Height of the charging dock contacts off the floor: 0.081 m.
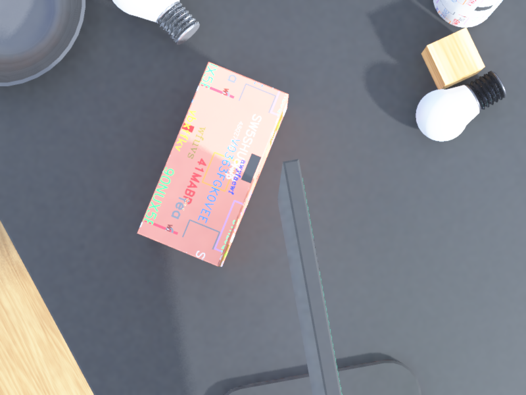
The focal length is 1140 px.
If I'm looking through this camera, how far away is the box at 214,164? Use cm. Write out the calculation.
Real size ≈ 14.2 cm
Endpoints: (179, 249), (249, 78)
Apparent size = √((249 − 179)² + (249 − 78)²) = 185 px
Depth = focal length × real size / apparent size = 1140 × 14.2 / 185 = 87.5 cm
